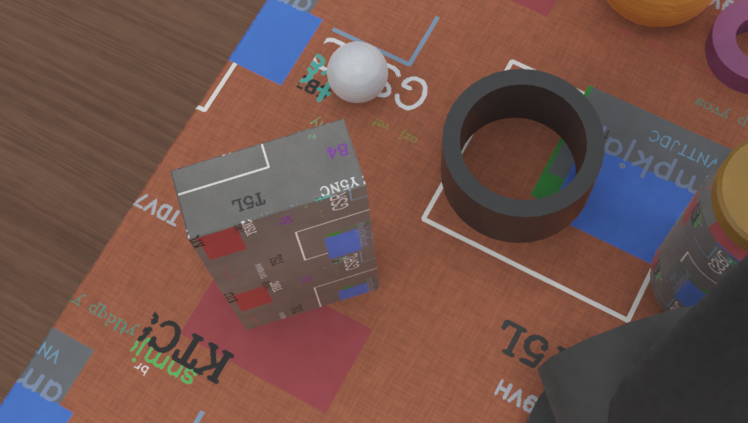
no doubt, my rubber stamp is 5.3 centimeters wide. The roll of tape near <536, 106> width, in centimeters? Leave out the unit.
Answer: 9.5
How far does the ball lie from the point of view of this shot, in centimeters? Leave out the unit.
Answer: 67.3
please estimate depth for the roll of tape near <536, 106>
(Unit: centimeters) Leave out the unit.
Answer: 67.7
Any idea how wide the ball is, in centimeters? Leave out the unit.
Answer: 3.8
